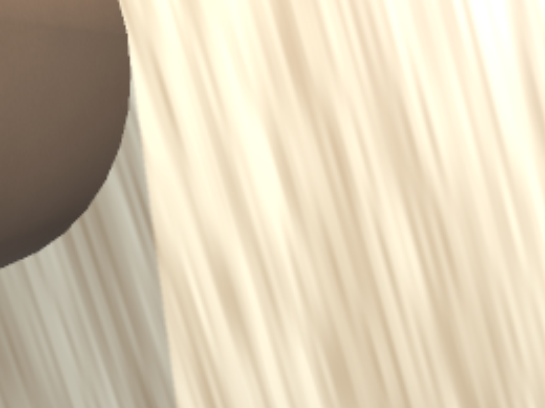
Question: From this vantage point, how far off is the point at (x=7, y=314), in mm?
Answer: The depth is 209 millimeters.

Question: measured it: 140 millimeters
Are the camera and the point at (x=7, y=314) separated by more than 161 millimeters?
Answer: Nope.

